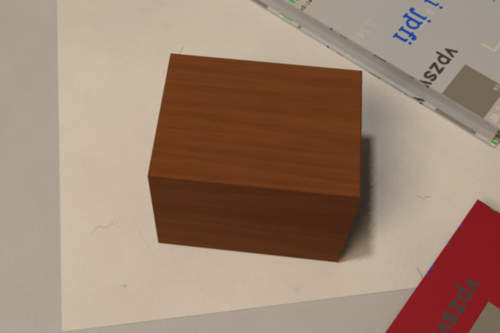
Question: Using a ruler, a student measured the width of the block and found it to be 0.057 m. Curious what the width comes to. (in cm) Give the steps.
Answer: Real size = 5.7 cm, as given
So the width is 5.7 cm.
